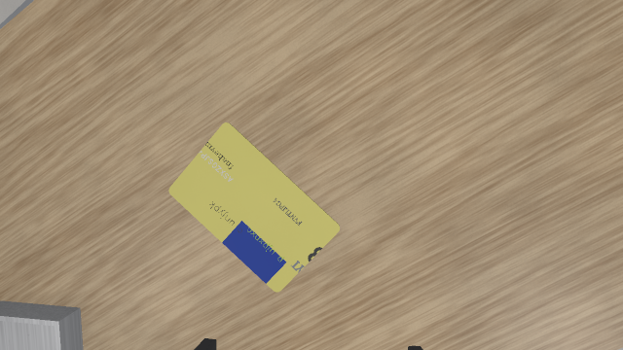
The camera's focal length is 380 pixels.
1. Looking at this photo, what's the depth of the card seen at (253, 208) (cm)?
20.9 cm from the camera.
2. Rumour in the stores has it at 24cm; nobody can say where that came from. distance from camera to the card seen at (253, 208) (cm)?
Roughly 20.9 cm from the viewpoint.
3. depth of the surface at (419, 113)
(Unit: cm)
That's 19.2 cm.
